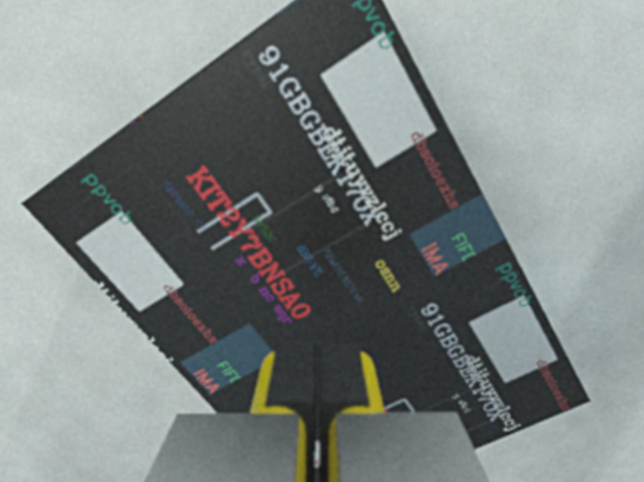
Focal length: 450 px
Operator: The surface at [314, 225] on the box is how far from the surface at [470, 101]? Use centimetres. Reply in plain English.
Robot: Straight-line distance, the surface at [314, 225] on the box to the surface at [470, 101]: 10.8cm.
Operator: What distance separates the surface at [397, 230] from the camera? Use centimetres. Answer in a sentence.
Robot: The surface at [397, 230] has a depth from the camera of 13.5cm.
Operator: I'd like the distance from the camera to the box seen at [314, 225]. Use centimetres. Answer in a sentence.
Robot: Measured from the camera, the box seen at [314, 225] is 13.5cm away.
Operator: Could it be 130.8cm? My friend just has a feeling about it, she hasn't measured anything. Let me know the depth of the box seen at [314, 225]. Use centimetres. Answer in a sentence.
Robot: The range from the camera to the box seen at [314, 225] is 13.5cm.
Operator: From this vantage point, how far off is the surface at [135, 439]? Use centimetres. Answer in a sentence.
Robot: The surface at [135, 439] has a depth from the camera of 27.9cm.
